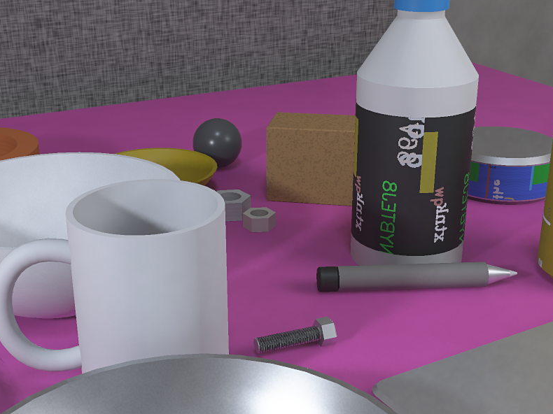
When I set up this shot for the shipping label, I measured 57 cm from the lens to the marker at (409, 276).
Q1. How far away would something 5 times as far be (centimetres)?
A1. That comes to 285 cm.

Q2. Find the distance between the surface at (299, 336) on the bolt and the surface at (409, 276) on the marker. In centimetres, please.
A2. It comes to 10.5 cm.

